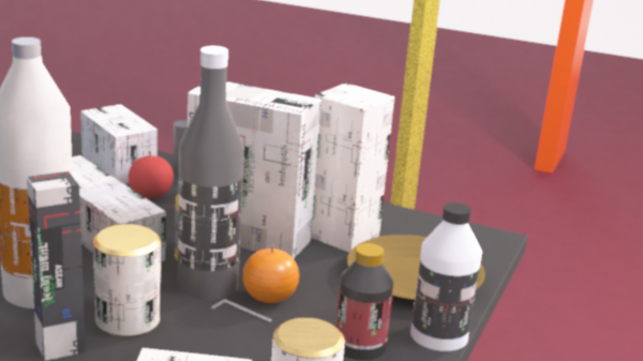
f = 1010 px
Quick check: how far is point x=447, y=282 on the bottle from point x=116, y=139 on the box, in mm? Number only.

587

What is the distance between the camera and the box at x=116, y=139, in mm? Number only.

1480

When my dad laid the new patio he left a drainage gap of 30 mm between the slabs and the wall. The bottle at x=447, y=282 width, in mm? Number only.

64

